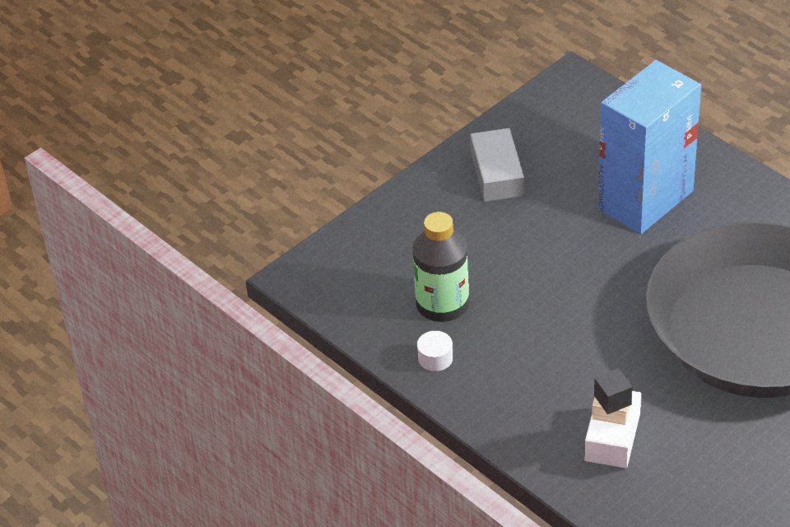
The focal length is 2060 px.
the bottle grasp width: 0.06 m
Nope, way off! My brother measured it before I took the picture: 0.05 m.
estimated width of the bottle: 0.05 m
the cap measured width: 0.03 m
